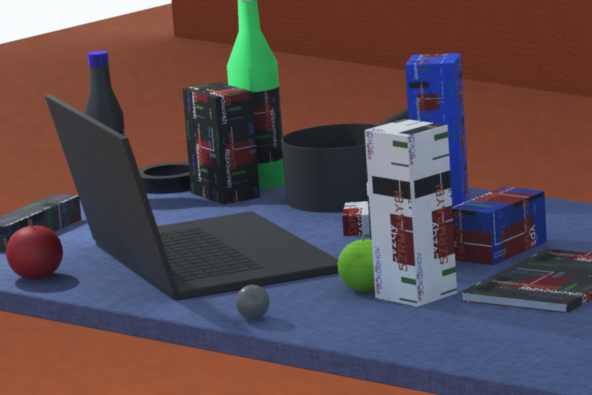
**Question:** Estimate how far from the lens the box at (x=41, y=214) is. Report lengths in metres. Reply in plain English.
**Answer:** Somewhere near 3.69m.

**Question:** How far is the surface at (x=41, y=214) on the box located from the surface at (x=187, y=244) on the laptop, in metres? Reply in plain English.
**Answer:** Approximately 0.26m.

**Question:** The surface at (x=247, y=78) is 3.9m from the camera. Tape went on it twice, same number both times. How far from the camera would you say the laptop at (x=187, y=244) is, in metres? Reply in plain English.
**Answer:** Depth: 3.58m.

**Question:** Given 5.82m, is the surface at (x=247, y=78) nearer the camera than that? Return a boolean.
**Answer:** true

